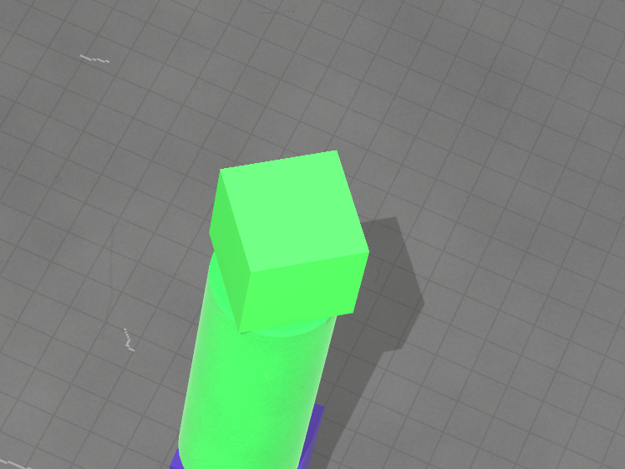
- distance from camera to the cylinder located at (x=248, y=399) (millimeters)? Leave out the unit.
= 636
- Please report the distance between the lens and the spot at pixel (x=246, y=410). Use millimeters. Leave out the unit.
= 641
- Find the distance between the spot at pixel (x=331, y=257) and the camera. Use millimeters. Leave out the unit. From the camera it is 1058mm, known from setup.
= 1058
